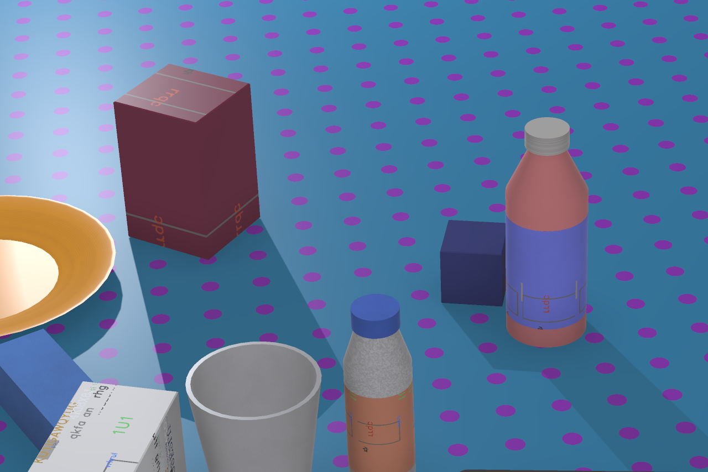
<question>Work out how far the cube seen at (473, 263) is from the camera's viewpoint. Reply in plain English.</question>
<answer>I'd say 1.51 m.</answer>
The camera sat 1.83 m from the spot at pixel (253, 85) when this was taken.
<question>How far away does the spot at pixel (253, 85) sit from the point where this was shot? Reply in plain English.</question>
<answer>The camera is 1.83 m from the spot at pixel (253, 85).</answer>
